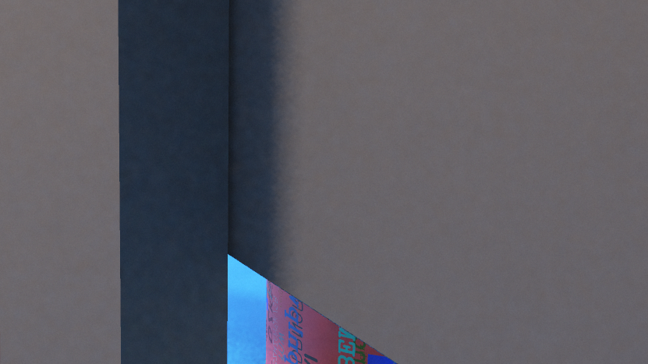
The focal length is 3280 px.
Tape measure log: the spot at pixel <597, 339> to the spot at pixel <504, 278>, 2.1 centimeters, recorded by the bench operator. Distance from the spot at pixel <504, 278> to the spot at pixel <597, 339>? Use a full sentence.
Taking depth into account, the spot at pixel <597, 339> and the spot at pixel <504, 278> are 2.1 centimeters apart.

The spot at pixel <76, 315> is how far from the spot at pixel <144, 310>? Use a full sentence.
As the crow flies, the spot at pixel <144, 310> to the spot at pixel <76, 315> is 1.6 centimeters.

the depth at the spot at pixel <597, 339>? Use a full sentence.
The distance between the lens and the spot at pixel <597, 339> is 42.6 centimeters.

